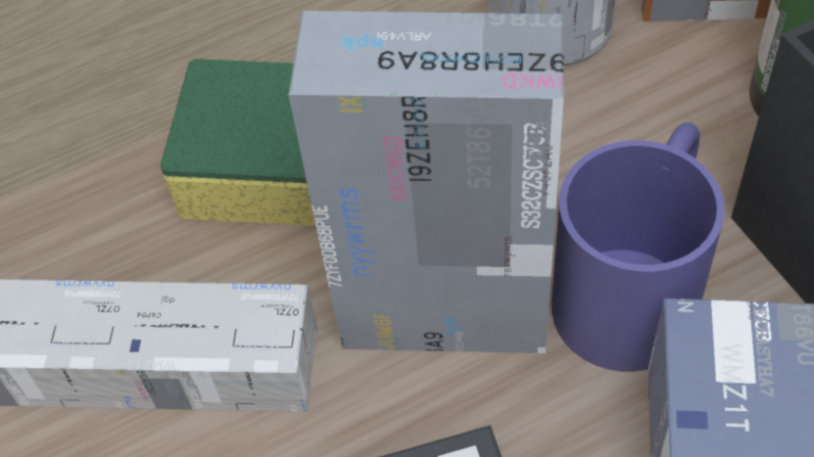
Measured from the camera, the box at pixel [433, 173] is 425 millimeters away.
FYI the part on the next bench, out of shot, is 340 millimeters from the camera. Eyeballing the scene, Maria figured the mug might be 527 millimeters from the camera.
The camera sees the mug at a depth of 538 millimeters.
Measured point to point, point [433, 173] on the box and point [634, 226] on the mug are 143 millimeters apart.
